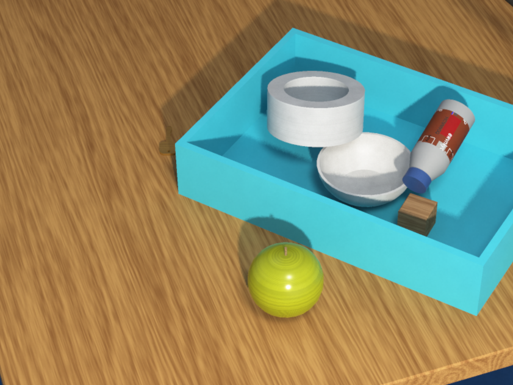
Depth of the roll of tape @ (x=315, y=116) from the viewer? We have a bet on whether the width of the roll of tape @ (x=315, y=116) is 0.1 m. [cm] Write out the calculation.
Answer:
Actual span ~ 11.1 cm
Edge pixels: (267, 108), (364, 110)
Apparent span = sqrt((364 - 267)**2 + (110 - 108)**2) = 97 px
Focal length ~ 1400 px
Distance from the camera = focal length * actual span / apparent span = 1400 * 11.1 / 97 = 160.2 cm
